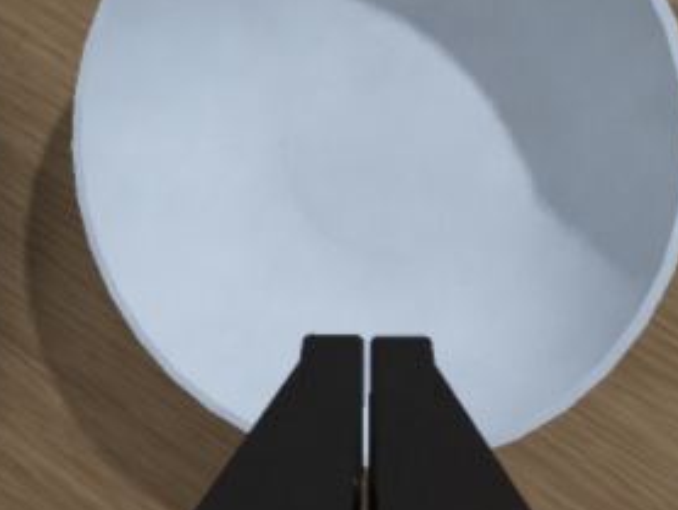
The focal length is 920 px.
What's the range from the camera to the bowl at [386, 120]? 27.7 cm
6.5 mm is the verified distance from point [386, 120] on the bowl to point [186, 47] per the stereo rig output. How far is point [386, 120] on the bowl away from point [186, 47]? That 6.5 mm doesn't fit this picture. I'd estimate 6.5 cm.
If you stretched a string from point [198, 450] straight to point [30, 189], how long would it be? 10.8 cm
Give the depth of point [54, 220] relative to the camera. 32.5 cm
